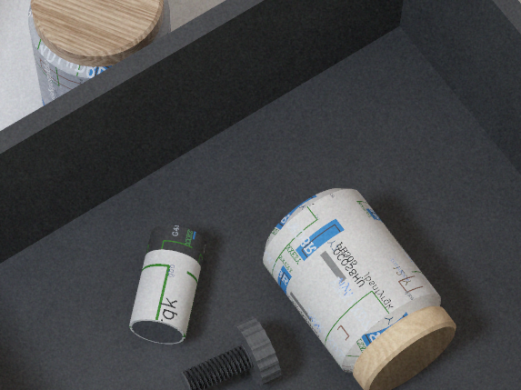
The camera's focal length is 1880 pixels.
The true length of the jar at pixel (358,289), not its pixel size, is 117mm.
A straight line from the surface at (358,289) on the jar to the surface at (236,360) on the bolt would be 82mm long.
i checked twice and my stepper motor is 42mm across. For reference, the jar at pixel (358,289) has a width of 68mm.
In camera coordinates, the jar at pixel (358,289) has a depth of 1052mm.
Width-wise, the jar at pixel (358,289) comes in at 68mm.
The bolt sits 1084mm from the camera.
